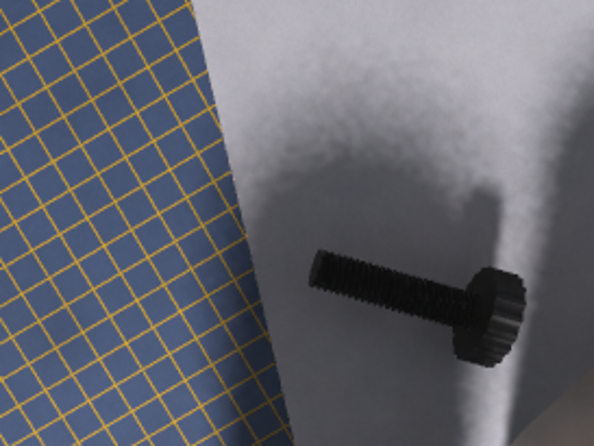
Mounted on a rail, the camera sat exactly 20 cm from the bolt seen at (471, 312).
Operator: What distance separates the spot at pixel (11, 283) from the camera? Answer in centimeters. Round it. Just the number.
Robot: 20
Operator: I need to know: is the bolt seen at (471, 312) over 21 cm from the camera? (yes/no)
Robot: No.
